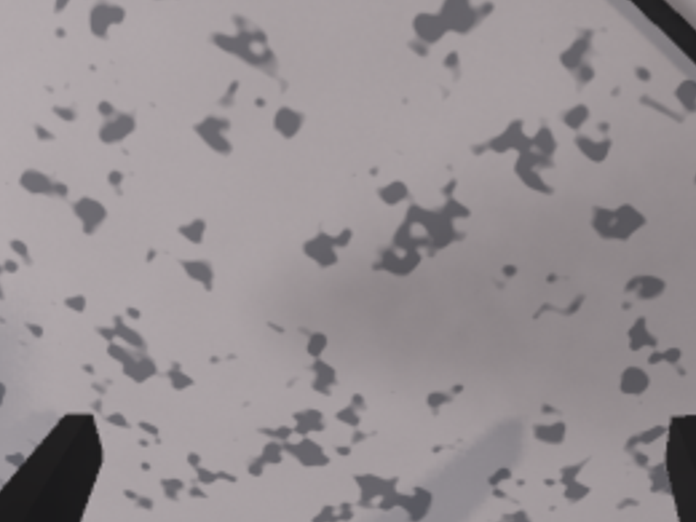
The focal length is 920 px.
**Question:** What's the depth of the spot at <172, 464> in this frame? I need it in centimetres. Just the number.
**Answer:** 15.1

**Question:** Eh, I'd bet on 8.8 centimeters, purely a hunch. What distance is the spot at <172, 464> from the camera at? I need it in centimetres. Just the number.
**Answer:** 15.1

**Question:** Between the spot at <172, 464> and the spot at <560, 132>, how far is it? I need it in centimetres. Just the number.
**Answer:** 8.4

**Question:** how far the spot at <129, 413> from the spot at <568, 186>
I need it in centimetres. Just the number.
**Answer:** 7.9

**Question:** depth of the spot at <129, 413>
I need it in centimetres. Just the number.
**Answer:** 14.7

